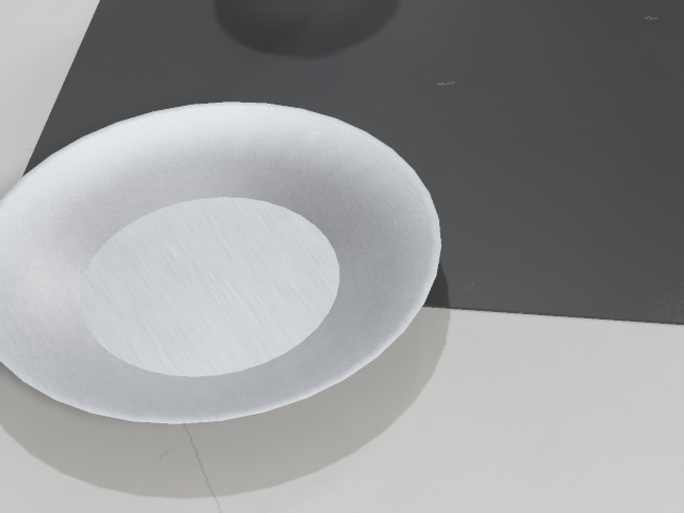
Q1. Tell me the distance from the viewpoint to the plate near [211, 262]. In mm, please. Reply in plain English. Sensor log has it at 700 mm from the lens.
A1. The plate near [211, 262] sits 700 mm from the camera.

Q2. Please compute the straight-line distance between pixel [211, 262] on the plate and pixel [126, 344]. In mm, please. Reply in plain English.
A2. Taking depth into account, pixel [211, 262] on the plate and pixel [126, 344] are 45 mm apart.

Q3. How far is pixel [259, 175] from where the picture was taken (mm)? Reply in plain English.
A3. The distance between the lens and pixel [259, 175] is 725 mm.

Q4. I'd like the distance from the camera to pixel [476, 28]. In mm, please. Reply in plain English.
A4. Seen from the camera, pixel [476, 28] lies at a depth of 792 mm.

